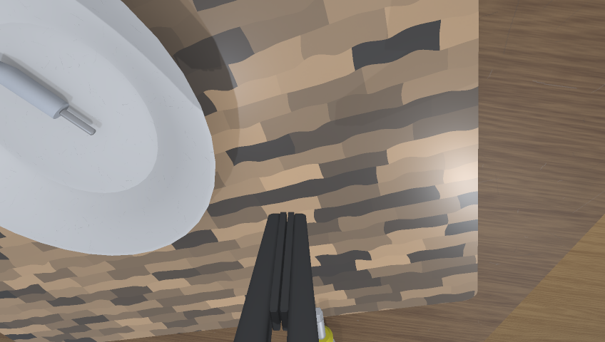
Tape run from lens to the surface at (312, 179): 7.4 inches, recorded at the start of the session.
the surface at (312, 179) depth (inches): 7.4
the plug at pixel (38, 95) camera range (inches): 6
